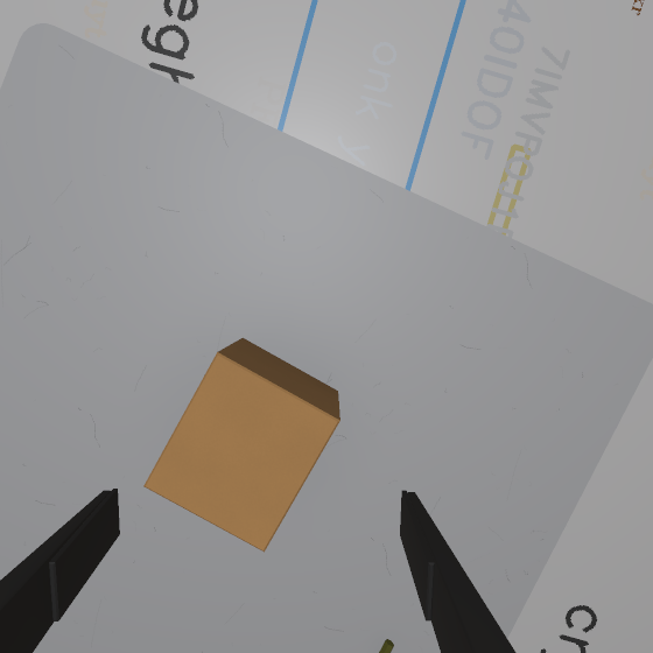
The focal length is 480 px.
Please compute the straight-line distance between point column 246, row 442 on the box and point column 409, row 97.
About 17.9 cm.
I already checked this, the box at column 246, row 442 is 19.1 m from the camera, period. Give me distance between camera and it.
About 19.1 cm, going by the photo. Is 19.1 m a typo?
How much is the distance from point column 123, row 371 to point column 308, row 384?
About 9.9 cm.
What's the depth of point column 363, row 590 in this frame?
About 25.5 cm.
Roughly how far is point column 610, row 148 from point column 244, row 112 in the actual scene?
About 18.1 cm.
